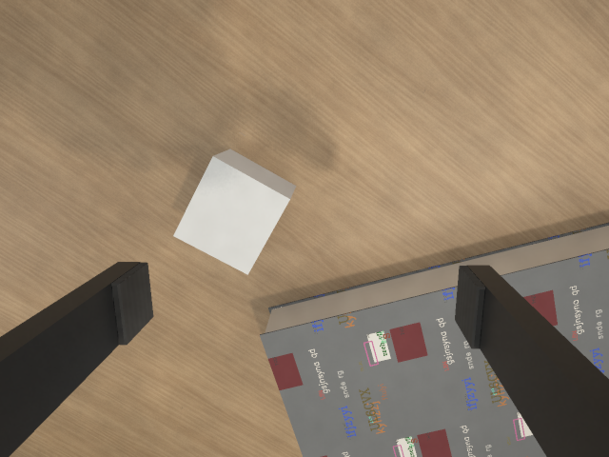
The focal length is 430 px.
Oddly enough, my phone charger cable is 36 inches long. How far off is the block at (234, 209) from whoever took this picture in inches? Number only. 8.7
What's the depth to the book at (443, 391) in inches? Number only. 9.7
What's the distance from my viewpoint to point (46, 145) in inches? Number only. 10.1
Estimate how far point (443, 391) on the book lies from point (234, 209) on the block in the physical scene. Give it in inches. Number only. 6.3
